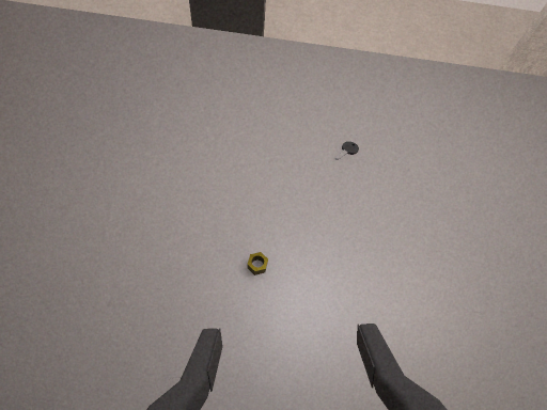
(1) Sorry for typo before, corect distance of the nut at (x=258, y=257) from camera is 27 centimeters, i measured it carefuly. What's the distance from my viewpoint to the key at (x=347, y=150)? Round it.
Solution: That's 37 centimeters.
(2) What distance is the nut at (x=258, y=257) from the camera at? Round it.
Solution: 27 centimeters.
